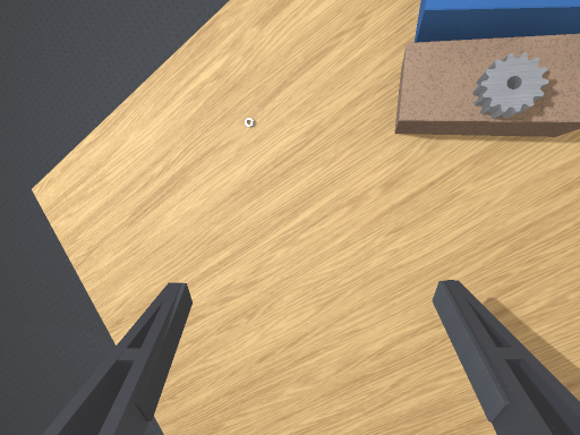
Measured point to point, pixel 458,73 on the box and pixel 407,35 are 3.7 inches apart.
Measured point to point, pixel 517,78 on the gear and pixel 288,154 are 8.6 inches apart.
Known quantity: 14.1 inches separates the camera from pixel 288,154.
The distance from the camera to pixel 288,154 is 14.1 inches.
